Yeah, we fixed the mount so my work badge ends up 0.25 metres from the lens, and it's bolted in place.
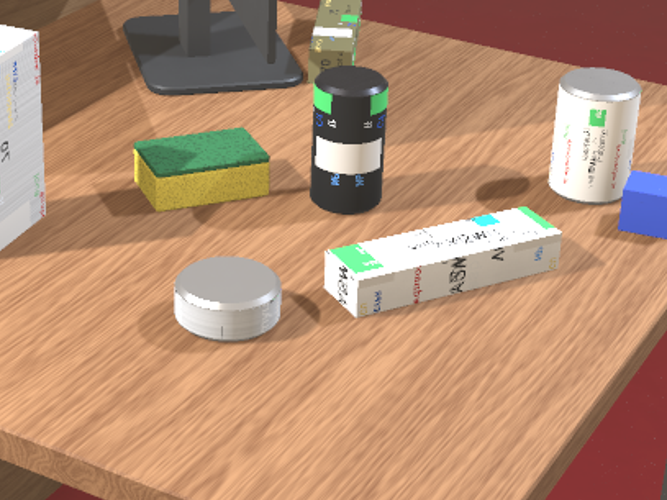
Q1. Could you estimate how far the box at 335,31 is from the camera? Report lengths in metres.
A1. 1.8

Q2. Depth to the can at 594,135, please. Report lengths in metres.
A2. 1.51

